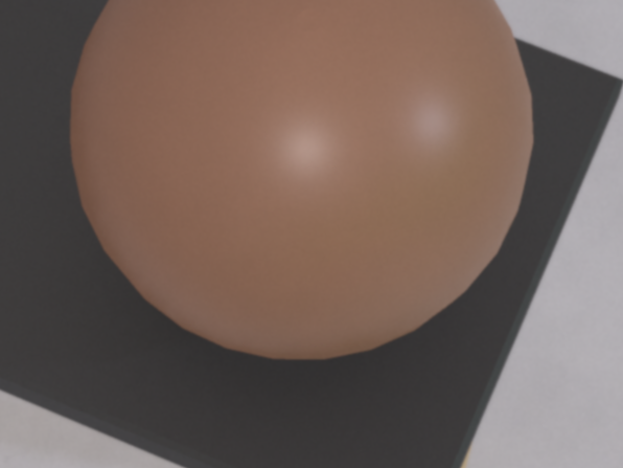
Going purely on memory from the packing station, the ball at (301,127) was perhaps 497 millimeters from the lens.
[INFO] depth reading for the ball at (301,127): 400 millimeters
